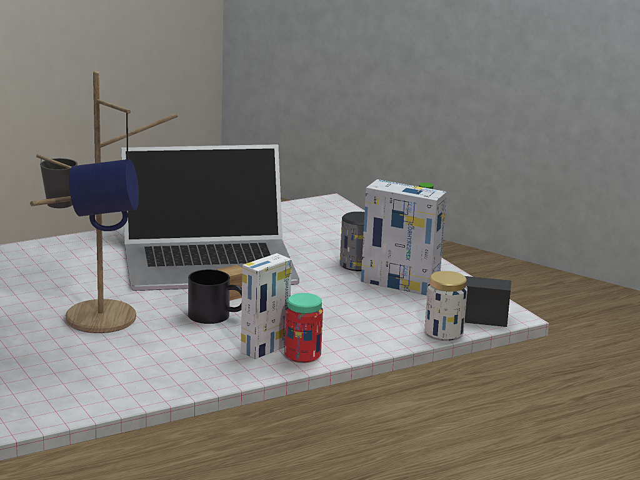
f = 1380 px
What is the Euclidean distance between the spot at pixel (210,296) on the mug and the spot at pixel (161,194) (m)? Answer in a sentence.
The straight-line distance between the spot at pixel (210,296) on the mug and the spot at pixel (161,194) is 0.45m.

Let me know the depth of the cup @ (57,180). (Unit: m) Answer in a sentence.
The depth of the cup @ (57,180) is 2.53m.

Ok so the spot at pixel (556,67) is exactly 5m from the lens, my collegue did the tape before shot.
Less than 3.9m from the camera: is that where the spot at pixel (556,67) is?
no

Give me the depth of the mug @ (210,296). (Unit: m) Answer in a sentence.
The range from the camera to the mug @ (210,296) is 2.52m.

